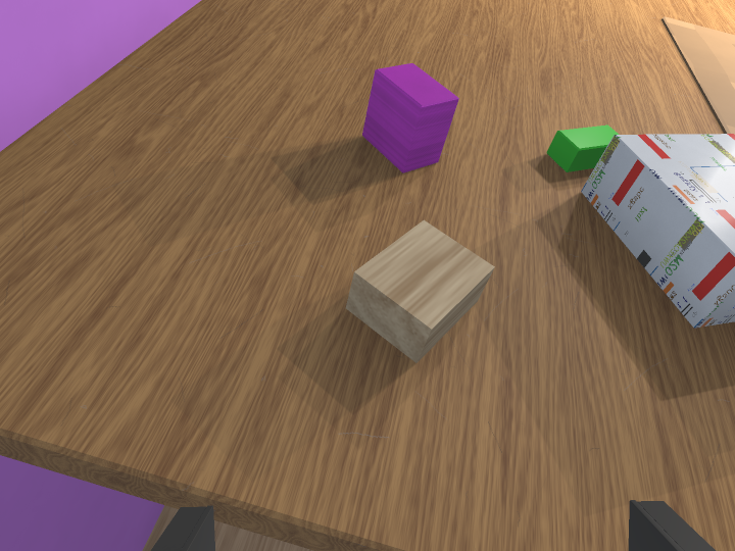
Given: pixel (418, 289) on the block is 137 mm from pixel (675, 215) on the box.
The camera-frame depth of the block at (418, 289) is 200 mm.
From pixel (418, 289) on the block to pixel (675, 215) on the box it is 137 mm.
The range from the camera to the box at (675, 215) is 248 mm.
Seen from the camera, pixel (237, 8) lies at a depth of 390 mm.
